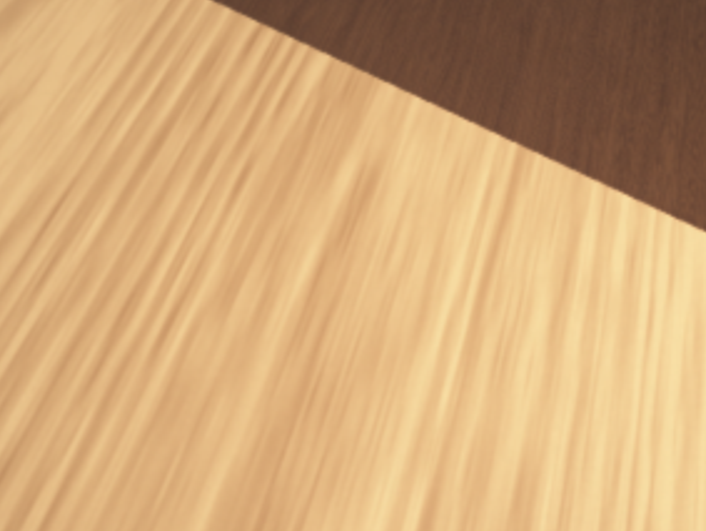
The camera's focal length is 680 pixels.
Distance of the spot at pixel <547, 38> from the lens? 189.5cm.
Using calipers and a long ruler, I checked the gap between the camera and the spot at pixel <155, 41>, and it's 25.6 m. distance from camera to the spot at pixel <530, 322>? 25.2cm.
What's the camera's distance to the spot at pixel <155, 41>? It looks closer to 25.6cm, so I'd double-check that 25.6 m.
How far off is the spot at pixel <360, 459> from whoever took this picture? 19.8cm.
